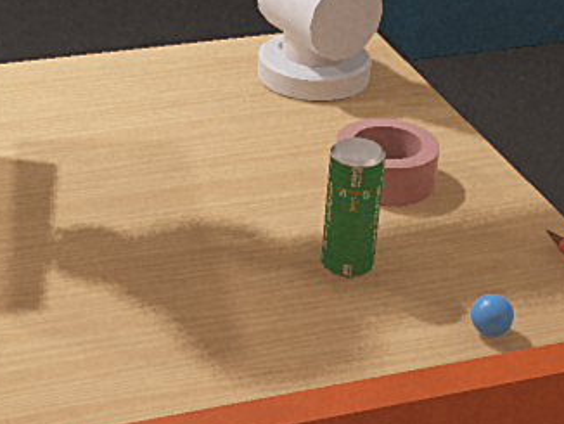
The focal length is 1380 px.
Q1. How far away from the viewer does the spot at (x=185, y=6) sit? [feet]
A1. 12.7ft

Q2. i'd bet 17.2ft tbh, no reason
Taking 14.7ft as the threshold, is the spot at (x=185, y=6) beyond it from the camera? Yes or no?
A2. no

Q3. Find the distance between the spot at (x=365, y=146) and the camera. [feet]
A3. 4.4ft

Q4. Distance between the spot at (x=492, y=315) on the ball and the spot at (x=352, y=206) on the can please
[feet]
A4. 0.5ft

